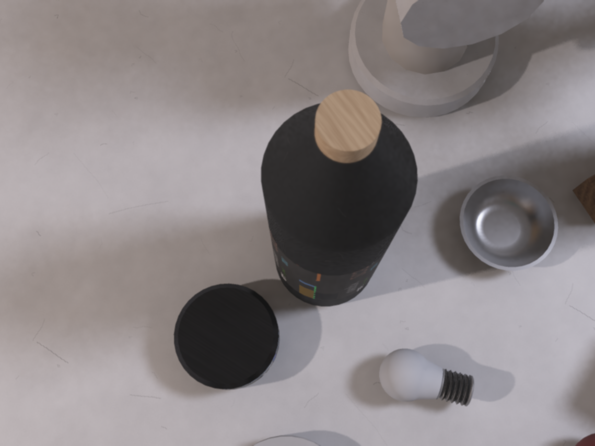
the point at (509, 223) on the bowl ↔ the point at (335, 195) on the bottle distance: 32 cm
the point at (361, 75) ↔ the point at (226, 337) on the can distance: 26 cm
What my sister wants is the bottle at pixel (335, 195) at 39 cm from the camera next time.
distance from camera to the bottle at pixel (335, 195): 36 cm
